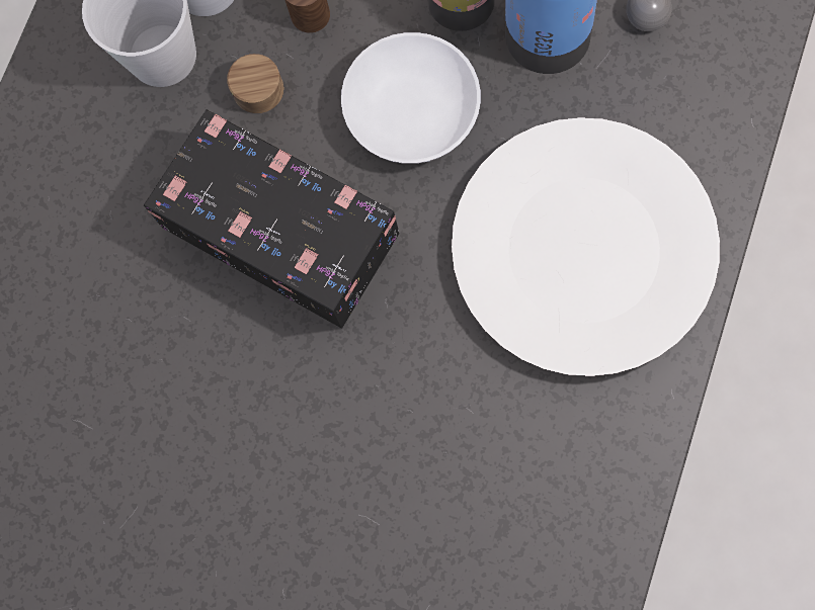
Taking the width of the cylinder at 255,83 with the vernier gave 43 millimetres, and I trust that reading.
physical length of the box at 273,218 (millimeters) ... 187
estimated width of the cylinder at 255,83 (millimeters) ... 43
